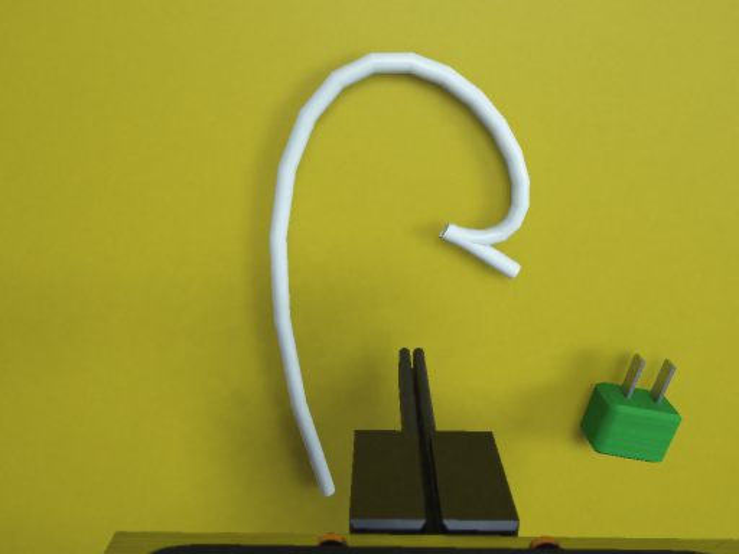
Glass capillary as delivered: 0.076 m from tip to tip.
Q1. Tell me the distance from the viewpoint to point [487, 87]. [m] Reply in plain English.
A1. It's roughly 0.188 m from the lens.

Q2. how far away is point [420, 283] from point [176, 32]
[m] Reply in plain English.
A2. Just about 0.126 m.

